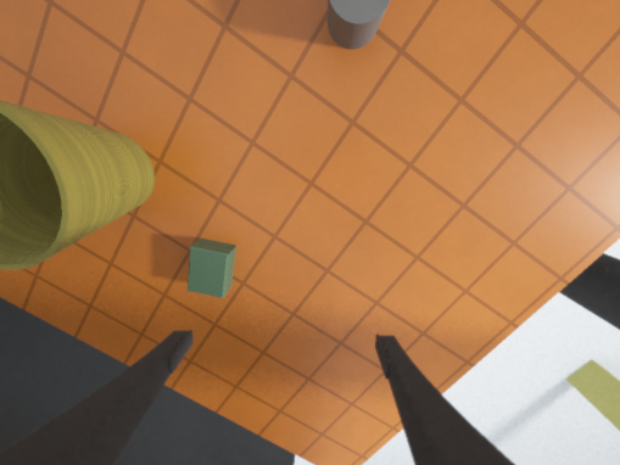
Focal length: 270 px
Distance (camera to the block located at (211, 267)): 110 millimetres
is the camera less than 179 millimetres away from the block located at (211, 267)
yes
